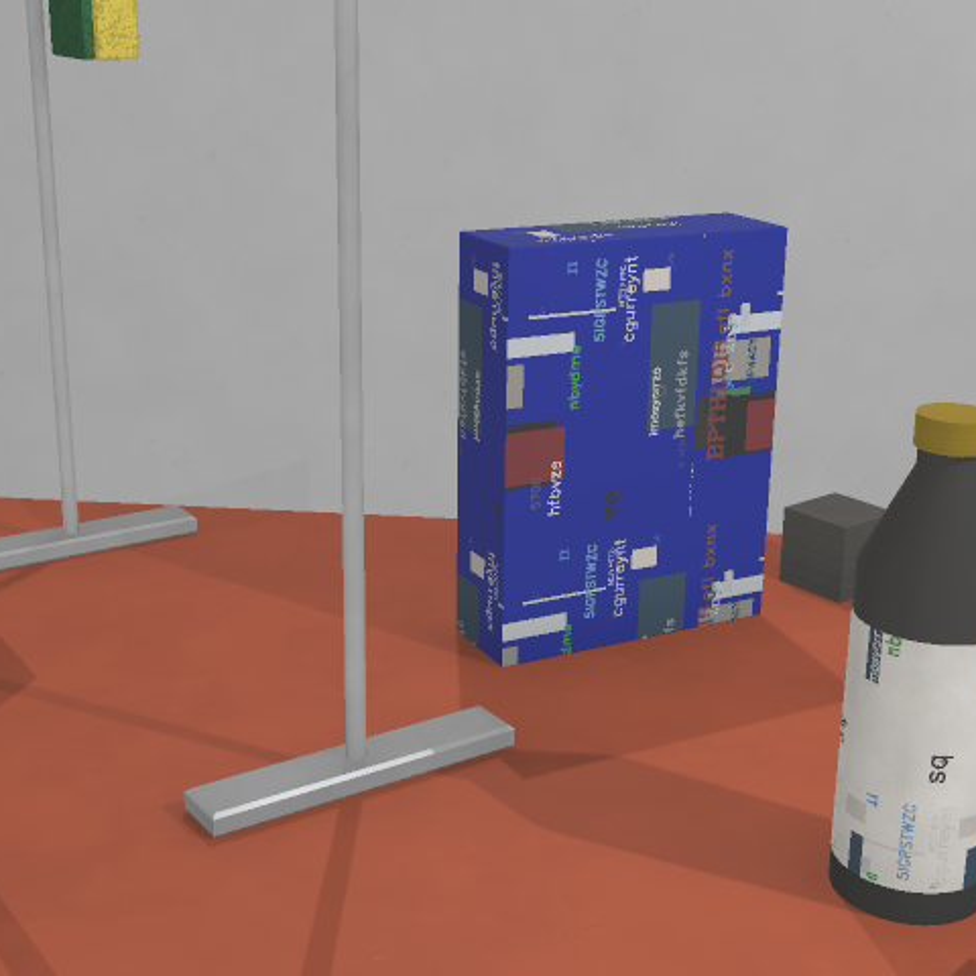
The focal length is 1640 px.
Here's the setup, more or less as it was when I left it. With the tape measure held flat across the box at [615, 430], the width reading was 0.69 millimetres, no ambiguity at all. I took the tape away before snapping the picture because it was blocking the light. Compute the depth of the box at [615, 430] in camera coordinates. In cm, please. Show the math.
0.69 millimetres can't be right, so I'll go by the picture.
Actual span ~ 18.1 cm
Endpoints: (457, 439), (770, 441)
Apparent span = sqrt((770 - 457)**2 + (441 - 439)**2) = 313 px
Distance = focal length * actual span / apparent span = 1640 * 18.1 / 313 = 94.8 cm
